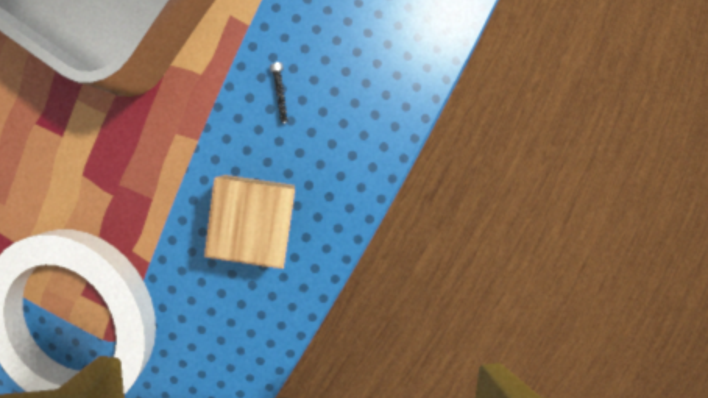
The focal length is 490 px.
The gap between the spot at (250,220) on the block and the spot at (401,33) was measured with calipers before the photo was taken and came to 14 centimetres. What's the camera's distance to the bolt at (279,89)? 26.7 centimetres
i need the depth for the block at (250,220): 23.7 centimetres
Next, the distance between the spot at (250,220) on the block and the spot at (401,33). 14 centimetres
